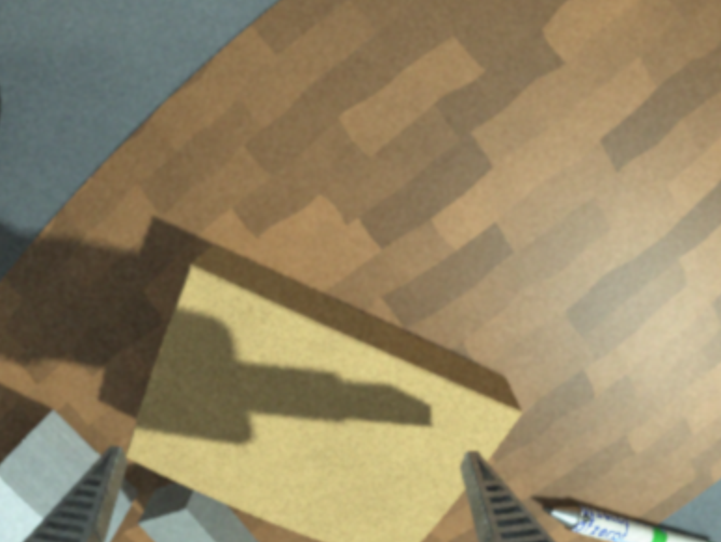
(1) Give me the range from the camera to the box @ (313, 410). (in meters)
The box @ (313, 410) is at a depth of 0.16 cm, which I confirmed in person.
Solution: Roughly 0.164 metres. The 0.16 cm figure must have the wrong number or unit.
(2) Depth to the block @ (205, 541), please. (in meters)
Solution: 0.187 metres.
